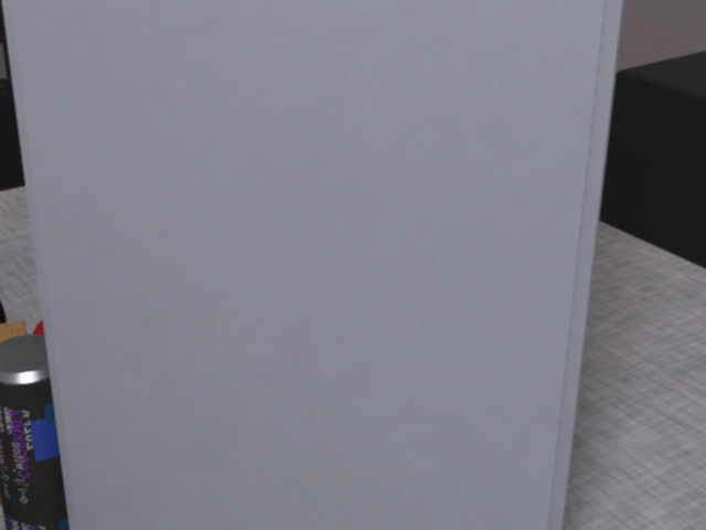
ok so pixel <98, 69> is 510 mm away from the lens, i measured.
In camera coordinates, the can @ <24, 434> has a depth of 637 mm.
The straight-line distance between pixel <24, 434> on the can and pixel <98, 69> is 239 mm.
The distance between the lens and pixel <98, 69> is 510 mm.
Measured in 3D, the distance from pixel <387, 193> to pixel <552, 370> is 113 mm.
